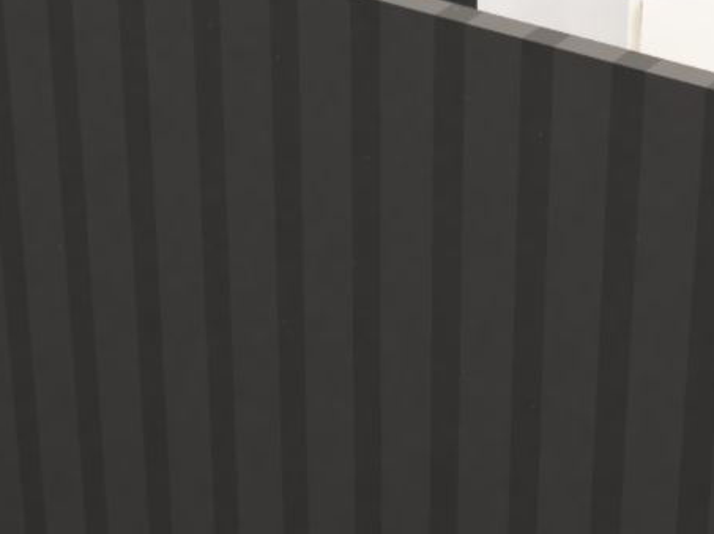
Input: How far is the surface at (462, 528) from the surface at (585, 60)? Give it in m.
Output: About 0.34 m
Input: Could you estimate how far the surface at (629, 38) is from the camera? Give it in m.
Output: About 1.74 m
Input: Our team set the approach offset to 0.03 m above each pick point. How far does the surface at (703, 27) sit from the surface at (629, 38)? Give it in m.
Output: About 0.05 m
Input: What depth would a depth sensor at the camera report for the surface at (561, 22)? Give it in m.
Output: About 1.85 m
